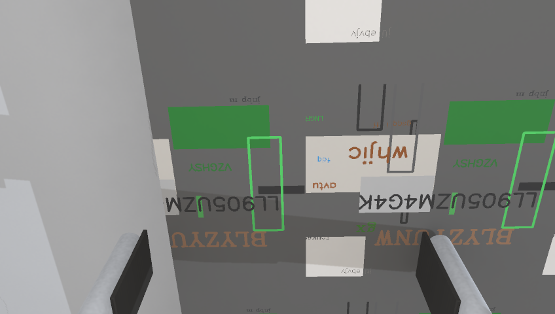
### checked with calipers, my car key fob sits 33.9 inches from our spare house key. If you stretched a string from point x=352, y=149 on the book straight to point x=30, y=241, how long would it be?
approx 4.5 inches

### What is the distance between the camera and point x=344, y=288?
4.4 inches, roughly.

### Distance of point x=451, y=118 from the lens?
Looks like 3.6 inches.

